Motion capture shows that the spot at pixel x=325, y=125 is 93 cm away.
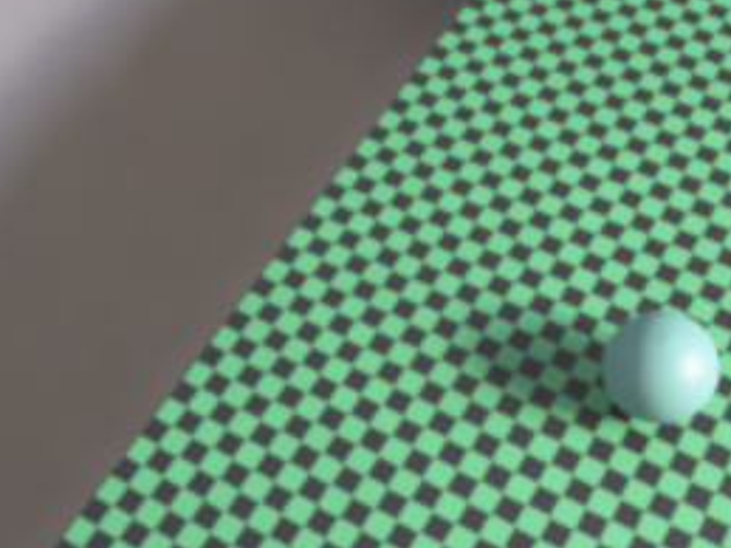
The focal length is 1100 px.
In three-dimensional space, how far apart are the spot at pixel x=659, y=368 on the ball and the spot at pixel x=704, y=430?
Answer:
~3.3 cm
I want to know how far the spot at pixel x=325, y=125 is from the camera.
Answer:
93 cm
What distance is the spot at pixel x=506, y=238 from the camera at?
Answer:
~34.2 cm
